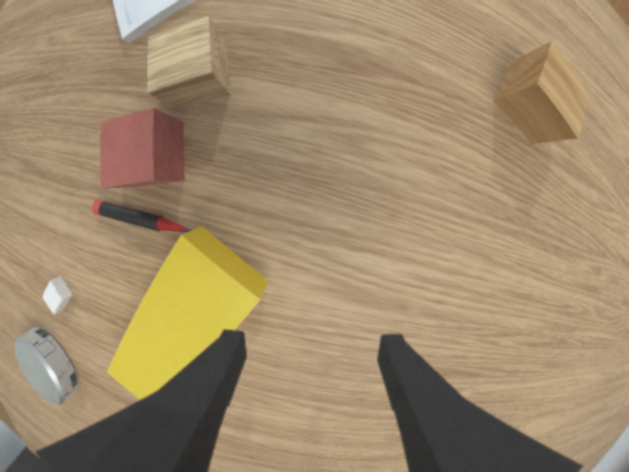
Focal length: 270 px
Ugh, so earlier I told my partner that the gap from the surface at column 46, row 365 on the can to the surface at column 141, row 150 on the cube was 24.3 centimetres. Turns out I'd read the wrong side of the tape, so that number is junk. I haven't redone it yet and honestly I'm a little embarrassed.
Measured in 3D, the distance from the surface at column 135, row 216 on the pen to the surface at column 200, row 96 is 8.7 centimetres.
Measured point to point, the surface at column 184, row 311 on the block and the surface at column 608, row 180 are 40.3 centimetres apart.
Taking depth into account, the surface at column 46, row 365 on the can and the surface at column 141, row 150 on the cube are 23.9 centimetres apart.
